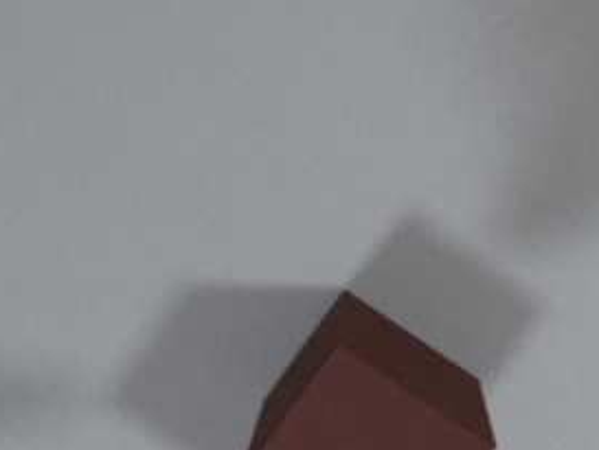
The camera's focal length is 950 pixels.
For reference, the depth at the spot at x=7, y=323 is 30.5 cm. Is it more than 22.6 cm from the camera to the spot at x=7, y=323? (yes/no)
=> yes
